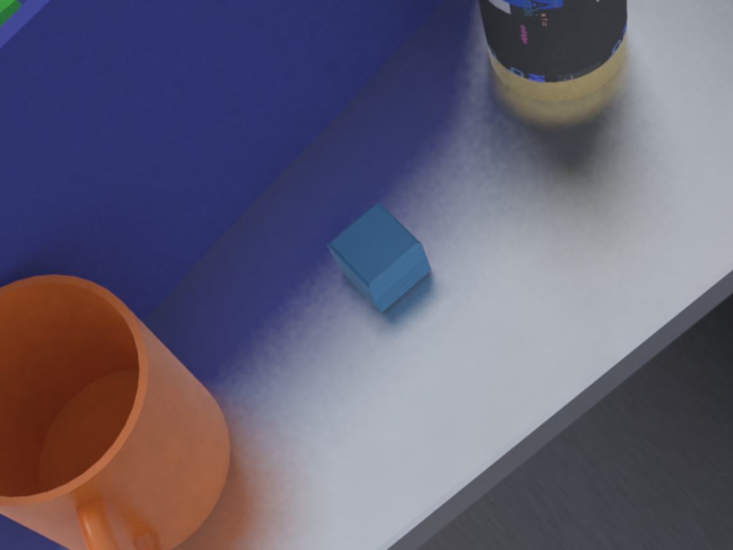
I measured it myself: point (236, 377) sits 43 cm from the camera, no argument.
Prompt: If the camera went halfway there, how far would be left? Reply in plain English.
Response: That comes to 21.5 cm.

